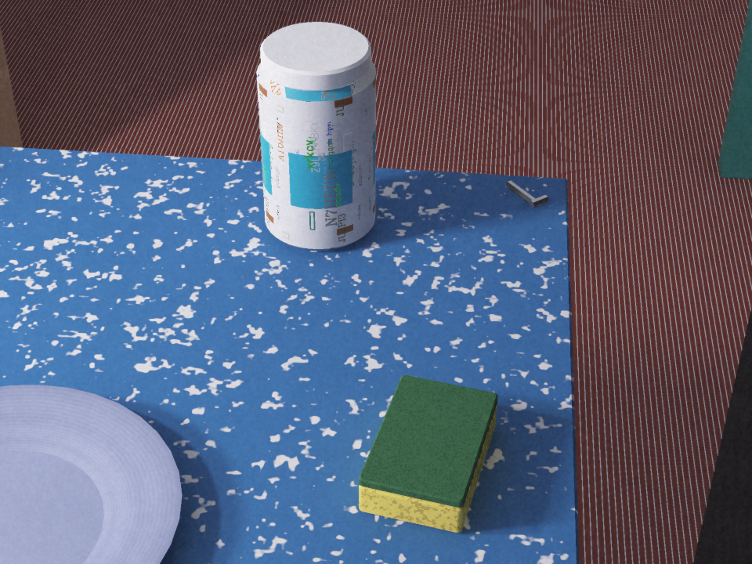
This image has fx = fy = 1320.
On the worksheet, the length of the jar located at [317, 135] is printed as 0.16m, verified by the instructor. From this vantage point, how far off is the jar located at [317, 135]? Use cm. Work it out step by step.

True span ≈ 16.0 cm (from the question)
Edge pixels: (316, 22), (316, 250)
Span in pixels = 250 - 22 = 228 px
Depth = focal length × true span / span in pixels = 1320 × 16.0 / 228 = 92.6 cm
